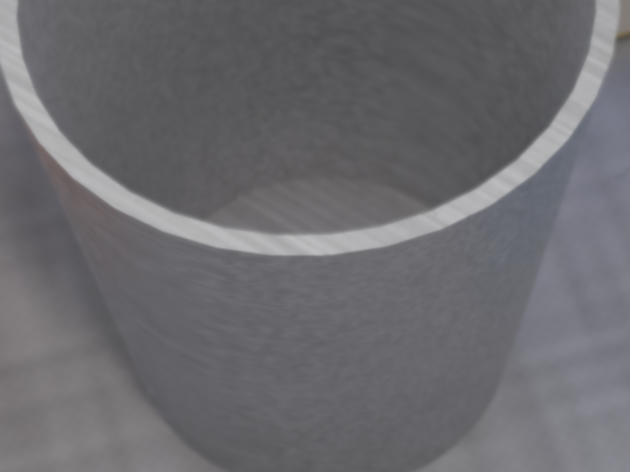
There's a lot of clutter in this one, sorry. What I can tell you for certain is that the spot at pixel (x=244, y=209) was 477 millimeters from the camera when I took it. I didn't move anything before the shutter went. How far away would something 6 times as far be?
2862 millimeters
